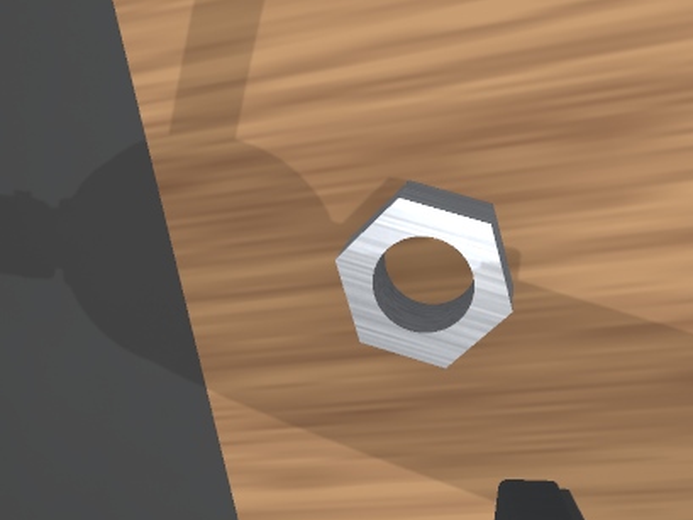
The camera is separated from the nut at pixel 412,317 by 21.2 cm.
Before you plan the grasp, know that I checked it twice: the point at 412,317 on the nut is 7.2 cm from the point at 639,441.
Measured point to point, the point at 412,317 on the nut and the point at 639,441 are 7.2 cm apart.
